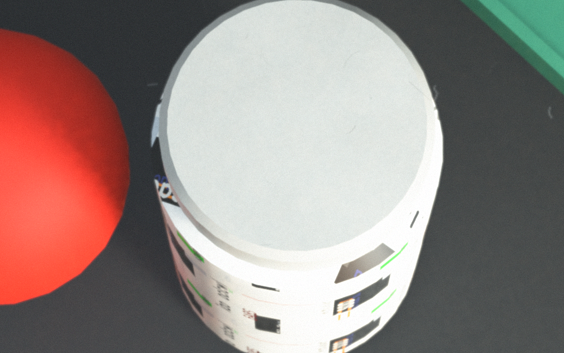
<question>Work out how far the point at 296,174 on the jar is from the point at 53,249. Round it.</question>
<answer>roughly 0.1 m</answer>
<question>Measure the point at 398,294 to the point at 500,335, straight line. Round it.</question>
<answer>roughly 0.05 m</answer>
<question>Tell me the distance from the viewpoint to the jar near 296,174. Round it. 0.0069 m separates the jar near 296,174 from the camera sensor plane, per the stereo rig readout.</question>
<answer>0.0069 m can't be right. It looks like about 0.5 m.</answer>
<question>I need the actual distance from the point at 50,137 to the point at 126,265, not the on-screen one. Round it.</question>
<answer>roughly 0.07 m</answer>
